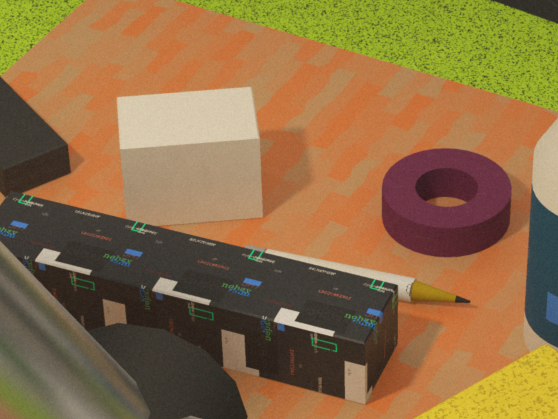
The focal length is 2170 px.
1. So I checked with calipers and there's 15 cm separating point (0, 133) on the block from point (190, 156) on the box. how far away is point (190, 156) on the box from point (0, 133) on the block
I'll go with the given 15 cm.
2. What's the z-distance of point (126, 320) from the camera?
The depth is 130 cm.
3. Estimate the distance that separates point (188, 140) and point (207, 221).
7 cm
